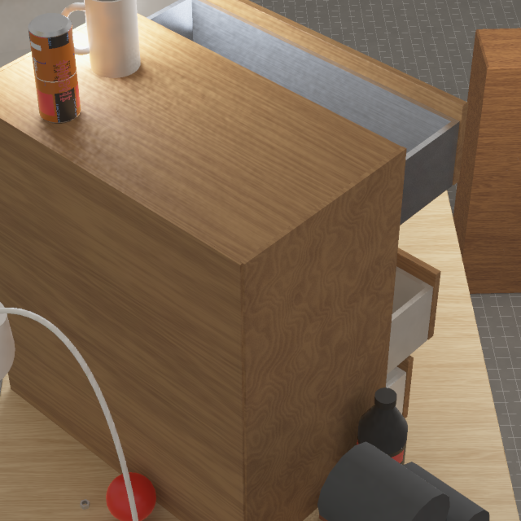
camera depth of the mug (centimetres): 174
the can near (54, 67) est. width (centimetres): 5
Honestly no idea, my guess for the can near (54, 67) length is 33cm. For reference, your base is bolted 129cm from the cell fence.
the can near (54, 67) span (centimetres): 14
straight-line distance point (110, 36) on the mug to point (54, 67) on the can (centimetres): 12
